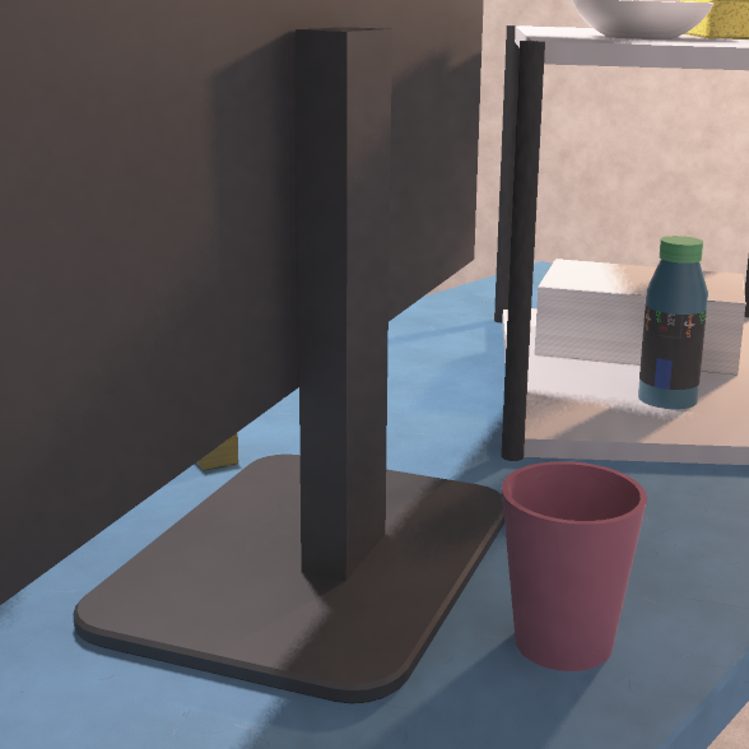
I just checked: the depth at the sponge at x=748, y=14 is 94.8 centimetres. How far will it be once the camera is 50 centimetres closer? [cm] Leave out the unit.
44.8
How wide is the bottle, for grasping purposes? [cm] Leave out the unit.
5
